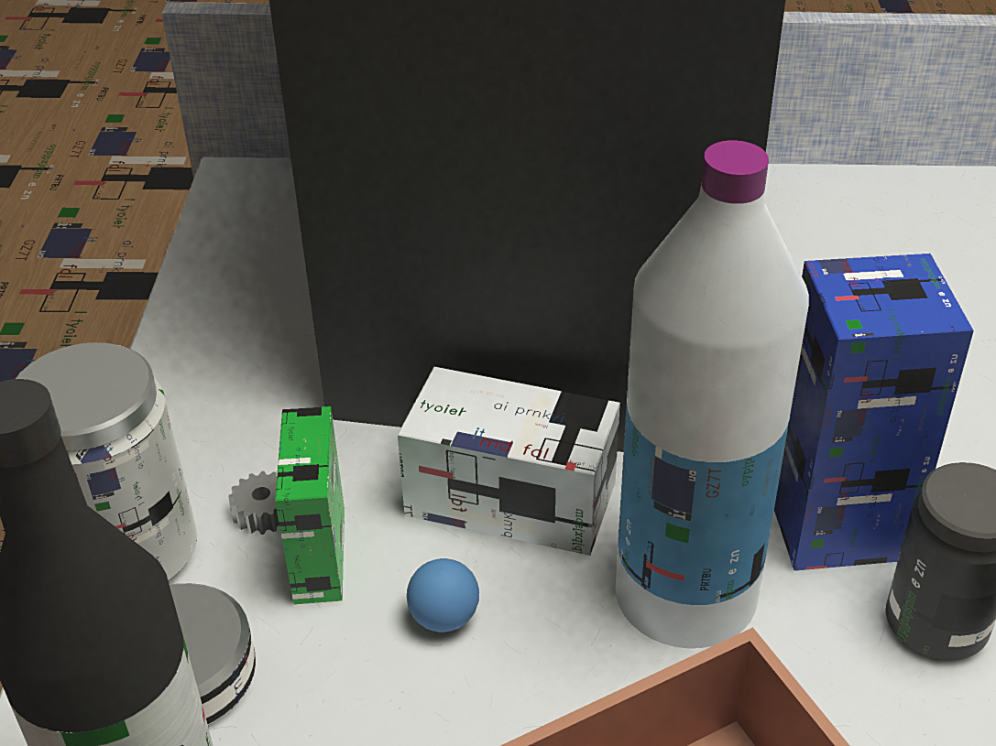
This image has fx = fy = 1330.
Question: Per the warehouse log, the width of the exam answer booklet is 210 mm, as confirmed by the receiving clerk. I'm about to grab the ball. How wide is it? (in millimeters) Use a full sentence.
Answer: The width of the ball is 41 mm.

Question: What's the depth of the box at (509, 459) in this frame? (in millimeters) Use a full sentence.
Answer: The camera sees the box at (509, 459) at a depth of 803 mm.

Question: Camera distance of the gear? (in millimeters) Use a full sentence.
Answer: The depth of the gear is 845 mm.

